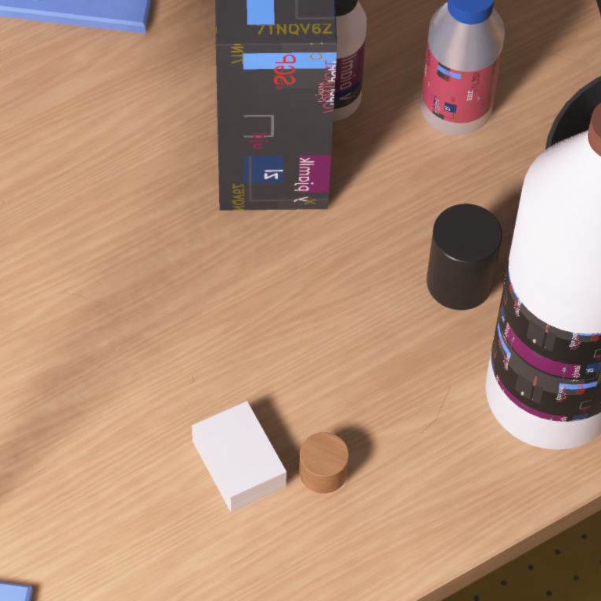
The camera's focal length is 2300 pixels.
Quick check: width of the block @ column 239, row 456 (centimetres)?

Around 4 cm, I'd say.

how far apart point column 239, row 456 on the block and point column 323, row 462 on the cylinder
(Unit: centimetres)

Approximately 5 cm.

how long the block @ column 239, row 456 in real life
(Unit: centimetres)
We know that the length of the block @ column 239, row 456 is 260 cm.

It looks closer to 6 cm, so I'd double-check that 260 cm.

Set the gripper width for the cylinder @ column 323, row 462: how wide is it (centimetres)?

I'd estimate 3 cm.

